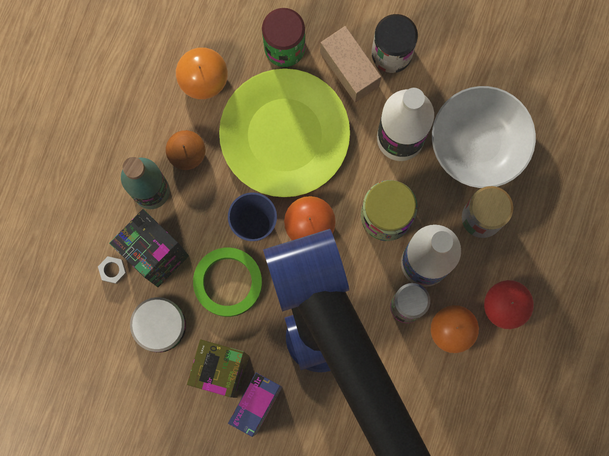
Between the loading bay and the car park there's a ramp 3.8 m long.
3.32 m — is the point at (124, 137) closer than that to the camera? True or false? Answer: True.
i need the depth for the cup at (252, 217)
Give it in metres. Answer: 2.28 m.
